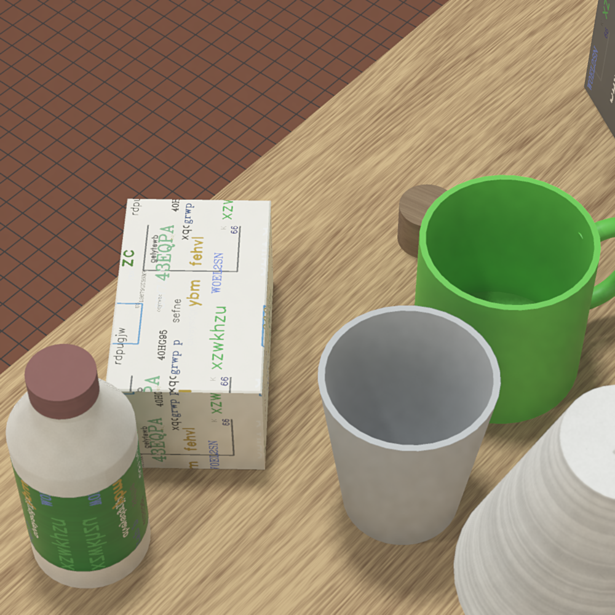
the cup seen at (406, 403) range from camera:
0.82 meters.
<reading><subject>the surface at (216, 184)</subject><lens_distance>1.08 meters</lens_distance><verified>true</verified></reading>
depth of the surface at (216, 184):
1.08 meters.
